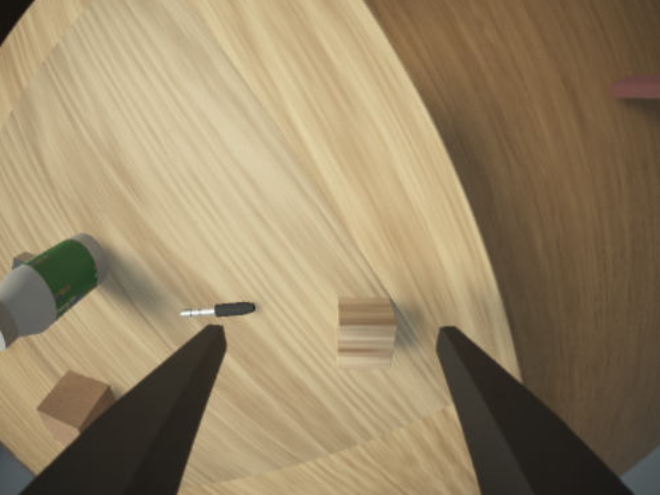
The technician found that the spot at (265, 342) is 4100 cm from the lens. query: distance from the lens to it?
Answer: About 23.8 cm, going by the photo. Is 4100 cm a typo?
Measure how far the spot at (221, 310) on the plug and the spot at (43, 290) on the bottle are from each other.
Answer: approx. 12.5 cm
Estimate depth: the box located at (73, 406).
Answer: approx. 22.1 cm
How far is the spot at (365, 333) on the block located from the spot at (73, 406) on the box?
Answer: approx. 29.3 cm
